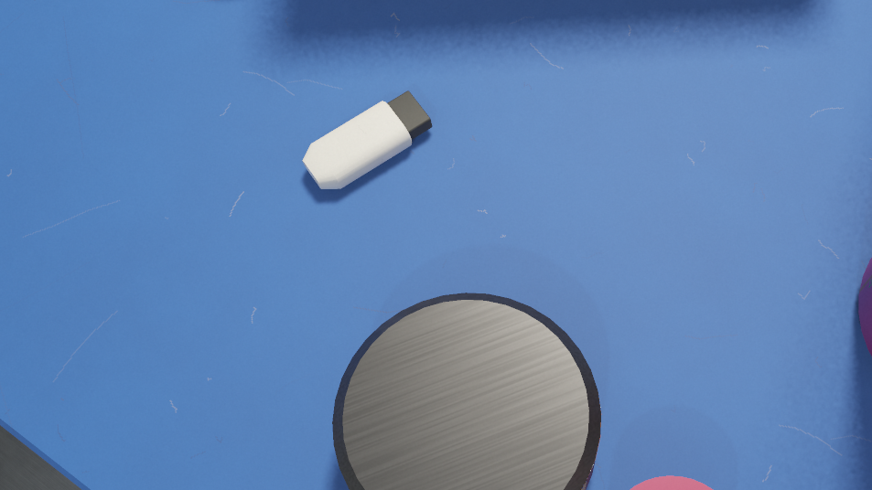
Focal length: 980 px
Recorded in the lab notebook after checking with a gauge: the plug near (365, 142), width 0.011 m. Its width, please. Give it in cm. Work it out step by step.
Actual size ≈ 1.1 cm (your figure)
No estimate is needed, so the answer is 1.1 cm.
